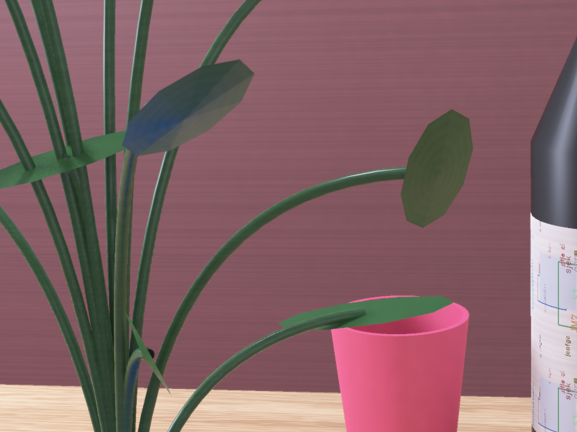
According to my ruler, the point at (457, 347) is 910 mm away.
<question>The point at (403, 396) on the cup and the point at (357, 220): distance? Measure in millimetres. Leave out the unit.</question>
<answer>597</answer>
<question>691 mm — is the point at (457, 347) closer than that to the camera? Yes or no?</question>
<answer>No.</answer>
